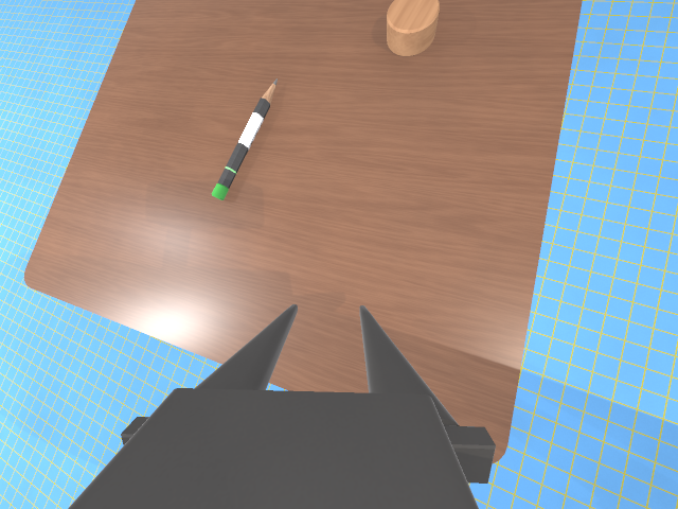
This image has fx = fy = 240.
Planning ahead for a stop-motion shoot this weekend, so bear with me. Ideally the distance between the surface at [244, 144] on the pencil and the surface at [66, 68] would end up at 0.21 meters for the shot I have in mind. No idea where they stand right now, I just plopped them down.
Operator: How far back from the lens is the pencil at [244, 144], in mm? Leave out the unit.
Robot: 202
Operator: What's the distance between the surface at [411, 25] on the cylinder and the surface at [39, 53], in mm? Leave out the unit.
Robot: 454
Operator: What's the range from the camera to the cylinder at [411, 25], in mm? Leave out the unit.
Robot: 175
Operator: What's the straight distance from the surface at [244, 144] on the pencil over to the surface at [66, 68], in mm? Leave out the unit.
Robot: 286
